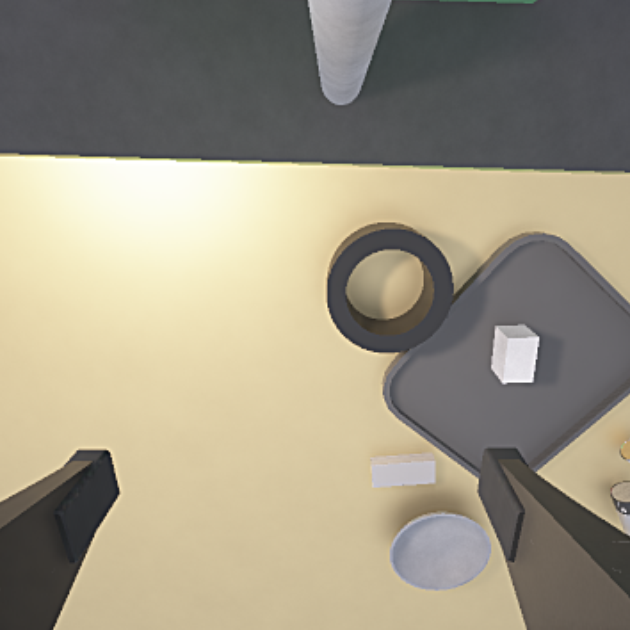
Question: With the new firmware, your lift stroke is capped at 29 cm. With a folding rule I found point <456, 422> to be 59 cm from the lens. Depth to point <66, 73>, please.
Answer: It's 135.2 cm away.

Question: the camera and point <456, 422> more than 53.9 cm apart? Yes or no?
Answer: Yes

